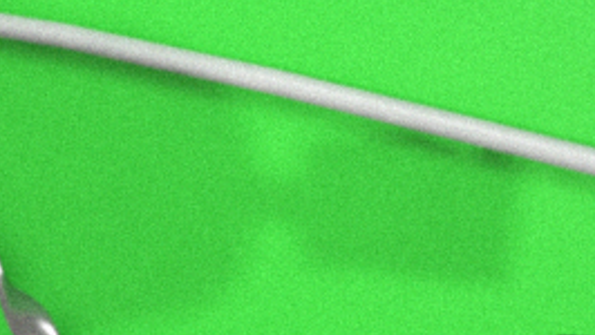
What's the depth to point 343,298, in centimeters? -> 21.1 cm.
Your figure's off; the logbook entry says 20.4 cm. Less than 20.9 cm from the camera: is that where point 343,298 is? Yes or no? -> Yes.
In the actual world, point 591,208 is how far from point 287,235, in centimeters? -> 6.5 cm.
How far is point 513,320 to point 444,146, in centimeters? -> 4.3 cm.
